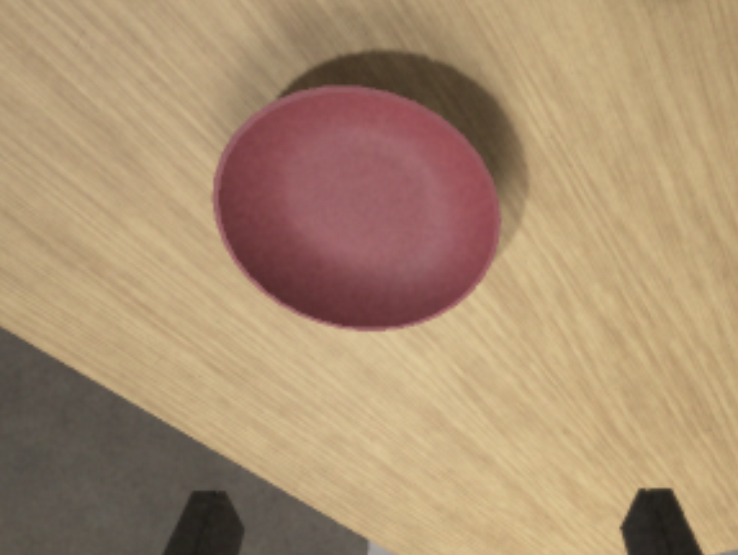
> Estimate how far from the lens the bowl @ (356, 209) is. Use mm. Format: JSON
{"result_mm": 318}
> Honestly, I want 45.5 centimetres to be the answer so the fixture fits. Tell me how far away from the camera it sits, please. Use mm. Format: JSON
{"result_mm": 318}
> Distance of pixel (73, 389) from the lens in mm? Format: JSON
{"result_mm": 683}
